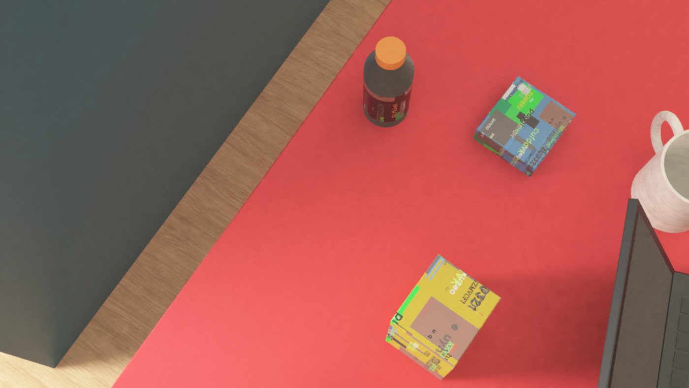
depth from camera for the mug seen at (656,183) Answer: 818 mm
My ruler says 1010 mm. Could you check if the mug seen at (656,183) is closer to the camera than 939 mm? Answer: No
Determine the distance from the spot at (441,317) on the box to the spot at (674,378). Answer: 334 mm
